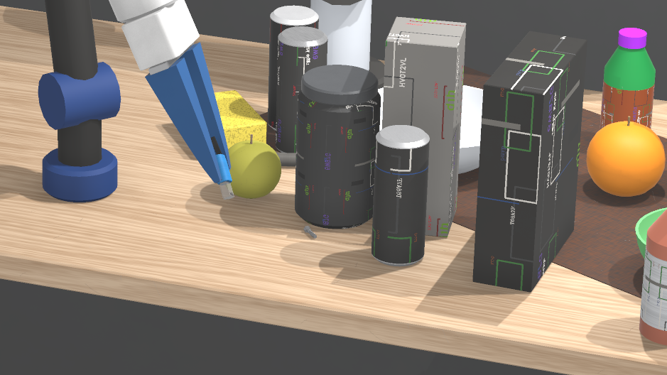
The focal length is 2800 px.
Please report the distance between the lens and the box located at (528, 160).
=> 8.8 feet
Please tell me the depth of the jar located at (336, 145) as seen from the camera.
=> 9.2 feet
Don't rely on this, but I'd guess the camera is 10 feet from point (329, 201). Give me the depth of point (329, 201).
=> 9.3 feet
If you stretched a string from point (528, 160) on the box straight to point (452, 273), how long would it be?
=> 0.5 feet
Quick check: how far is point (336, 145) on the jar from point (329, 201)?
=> 0.2 feet
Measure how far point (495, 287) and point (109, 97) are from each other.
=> 1.5 feet
